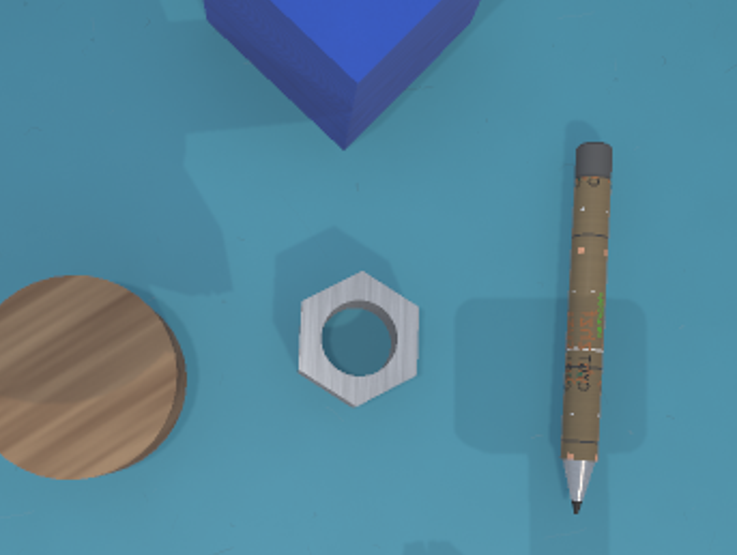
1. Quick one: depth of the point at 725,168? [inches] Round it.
12 inches.
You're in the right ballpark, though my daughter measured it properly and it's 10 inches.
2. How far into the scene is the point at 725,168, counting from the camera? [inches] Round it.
10 inches.
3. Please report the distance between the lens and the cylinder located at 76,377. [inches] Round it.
8 inches.
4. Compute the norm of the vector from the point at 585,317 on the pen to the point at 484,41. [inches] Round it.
3 inches.
